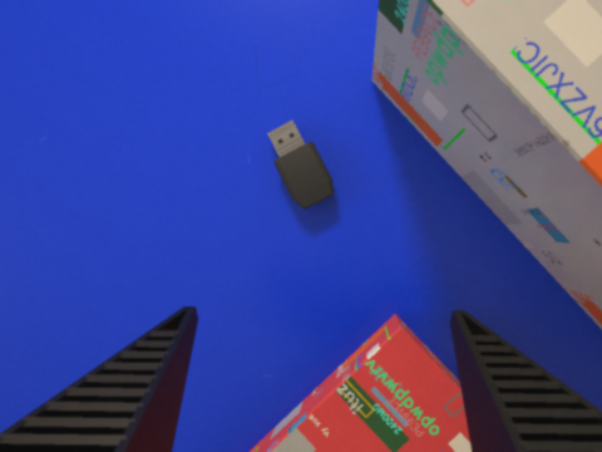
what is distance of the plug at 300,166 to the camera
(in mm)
That's 191 millimeters.
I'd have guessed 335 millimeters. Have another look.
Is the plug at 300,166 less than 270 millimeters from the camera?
Yep.
